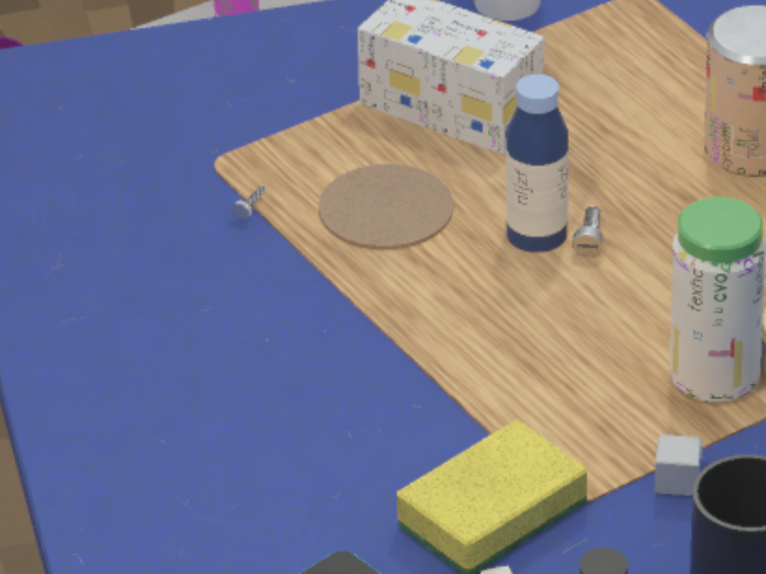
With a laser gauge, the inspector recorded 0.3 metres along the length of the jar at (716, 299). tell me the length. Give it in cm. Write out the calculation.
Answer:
True size: about 30.0 cm (as stated)
No estimate is needed, so the answer is 30.0 cm.
